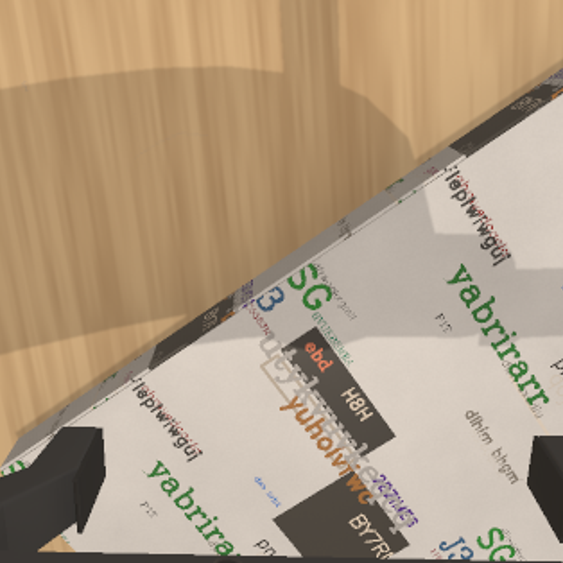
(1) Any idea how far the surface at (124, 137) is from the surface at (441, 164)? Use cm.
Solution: approximately 9.6 cm
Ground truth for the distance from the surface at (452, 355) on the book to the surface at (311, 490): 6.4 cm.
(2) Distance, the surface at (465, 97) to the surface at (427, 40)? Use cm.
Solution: approximately 2.1 cm
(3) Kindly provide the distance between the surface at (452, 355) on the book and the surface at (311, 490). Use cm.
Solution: 6.4 cm
